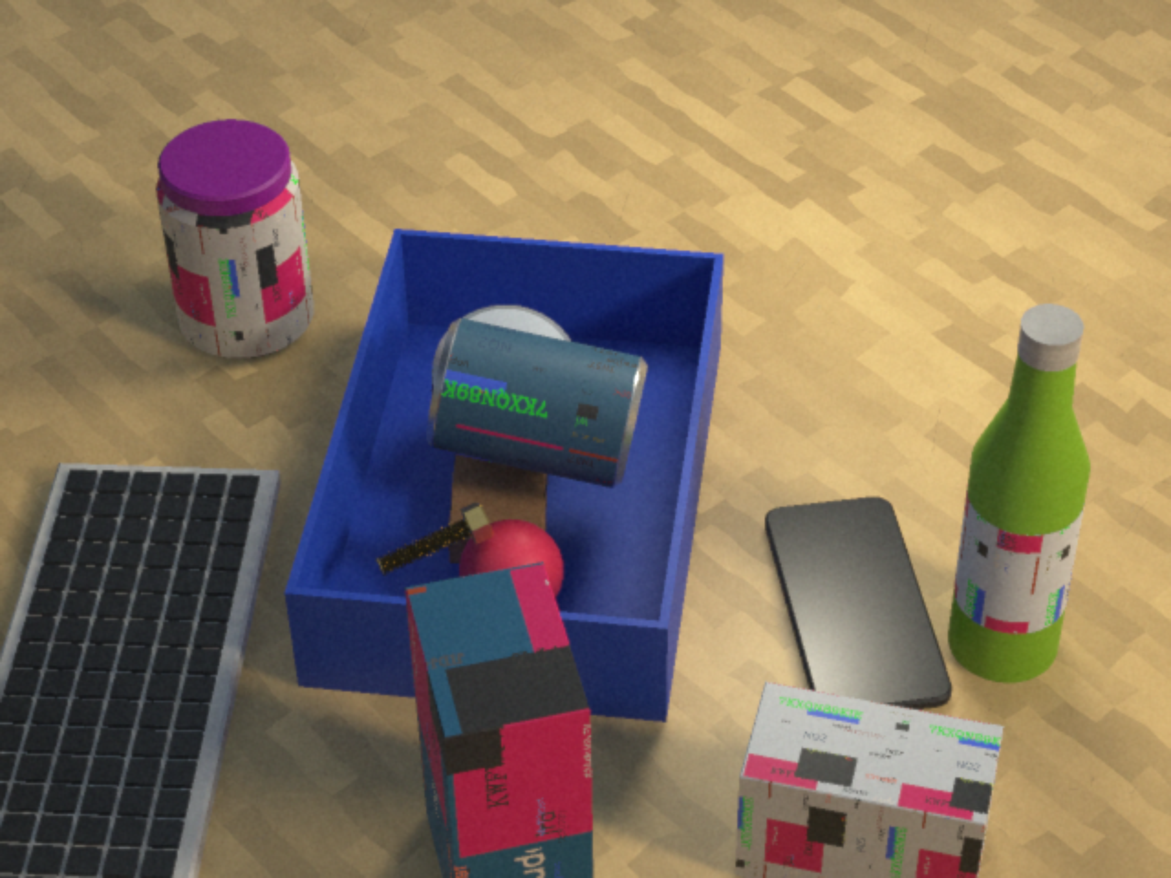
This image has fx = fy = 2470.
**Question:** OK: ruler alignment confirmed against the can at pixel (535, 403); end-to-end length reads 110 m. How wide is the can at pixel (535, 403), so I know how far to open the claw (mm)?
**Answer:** 72 millimeters.

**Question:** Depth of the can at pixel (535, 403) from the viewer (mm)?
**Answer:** 1323 millimeters.

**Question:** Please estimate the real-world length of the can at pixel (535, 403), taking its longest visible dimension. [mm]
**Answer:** It looks closer to 108 millimeters, so I'd double-check that 110 m.

